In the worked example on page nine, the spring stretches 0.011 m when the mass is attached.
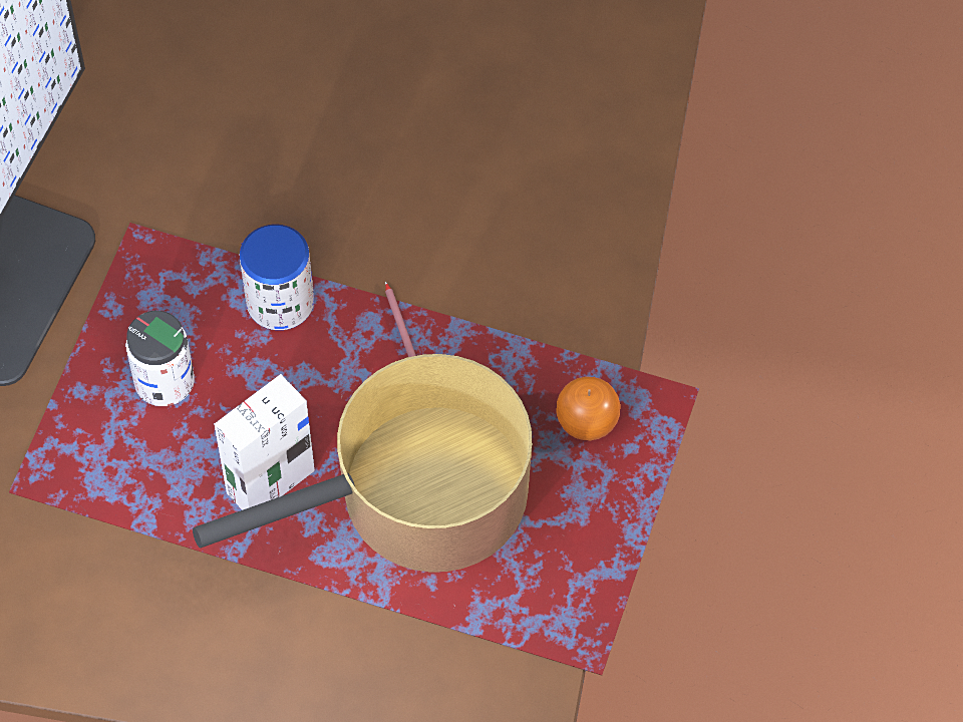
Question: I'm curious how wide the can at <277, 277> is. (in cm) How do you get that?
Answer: Depth ≈ 326.0 cm
Edge pixels: (243, 281), (310, 273)
Size in pixels = √((310 - 243)² + (281 - 273)²) = 67 px
Focal length ≈ 3070 px
True size = depth × size in pixels / focal length = 326.0 × 67 / 3070 = 7.1 cm
